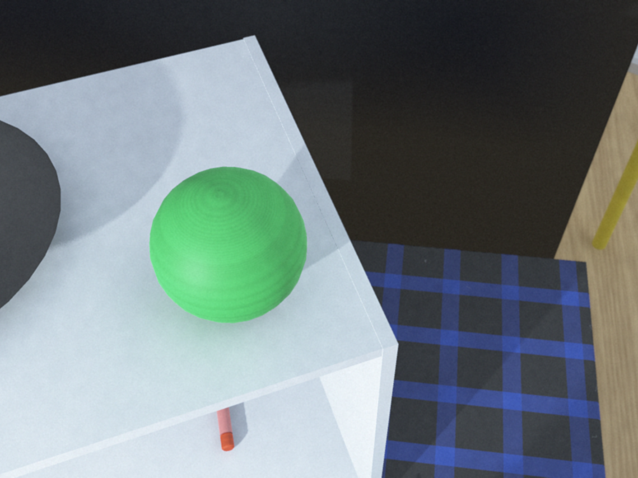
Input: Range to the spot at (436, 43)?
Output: 23.6 inches
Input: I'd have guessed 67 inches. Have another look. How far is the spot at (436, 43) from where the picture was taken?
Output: 23.6 inches
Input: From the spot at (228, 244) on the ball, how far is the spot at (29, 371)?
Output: 4.4 inches
